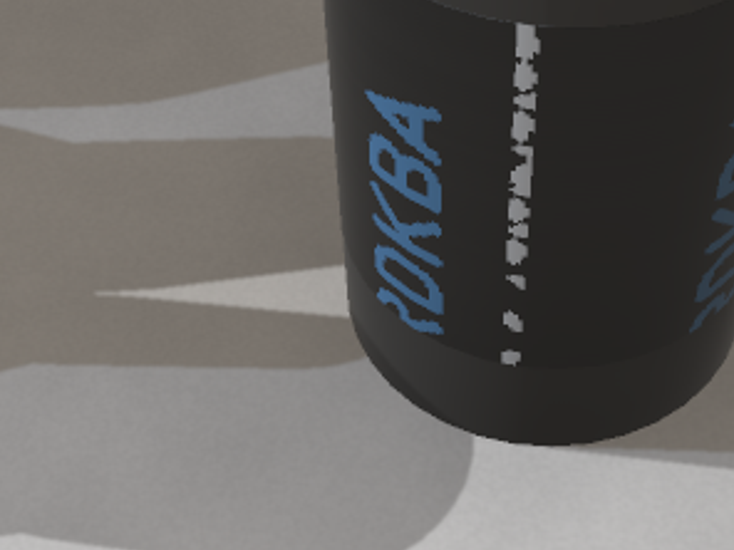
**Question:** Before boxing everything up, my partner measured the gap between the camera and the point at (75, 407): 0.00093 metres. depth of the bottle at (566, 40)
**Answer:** Around 0.134 metres

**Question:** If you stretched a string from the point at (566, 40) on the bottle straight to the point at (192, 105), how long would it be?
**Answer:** Around 0.092 metres

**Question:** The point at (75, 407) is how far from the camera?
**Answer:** About 0.187 metres, going by the photo. Is 0.00093 metres a typo?

